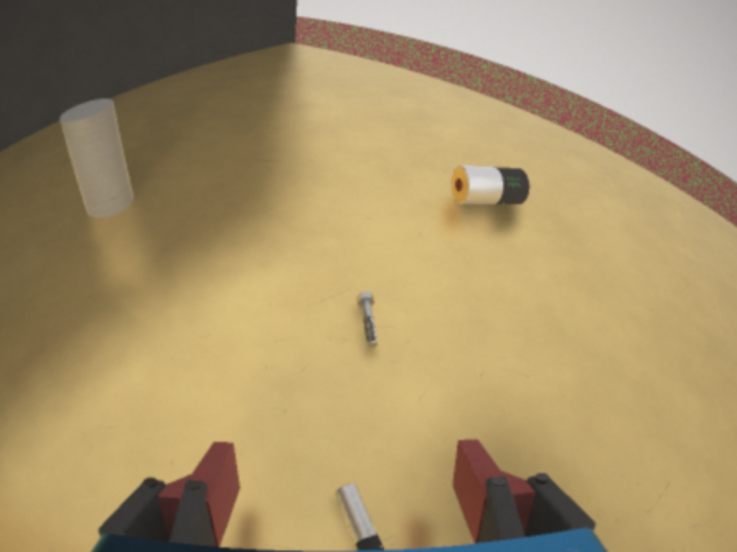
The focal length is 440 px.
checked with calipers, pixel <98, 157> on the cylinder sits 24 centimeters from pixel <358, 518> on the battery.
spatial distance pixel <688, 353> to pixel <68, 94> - 59.4 centimeters
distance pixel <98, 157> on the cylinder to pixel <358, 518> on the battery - 24 centimeters
